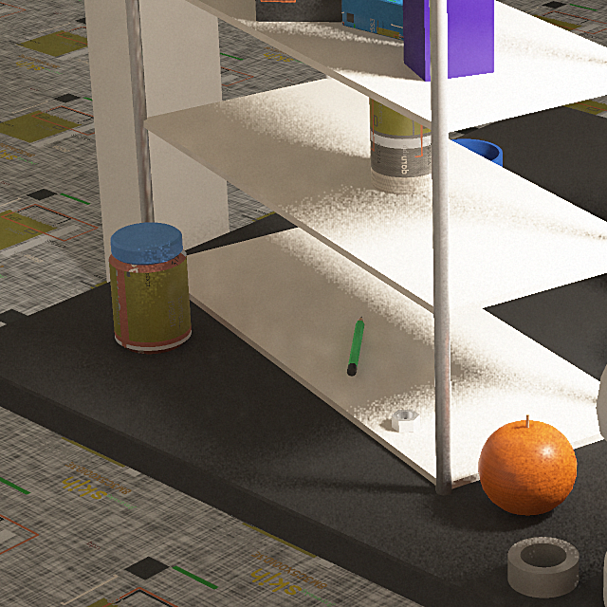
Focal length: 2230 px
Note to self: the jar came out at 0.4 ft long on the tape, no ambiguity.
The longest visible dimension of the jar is 0.4 ft.
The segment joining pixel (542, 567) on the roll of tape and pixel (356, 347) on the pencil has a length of 1.4 ft.
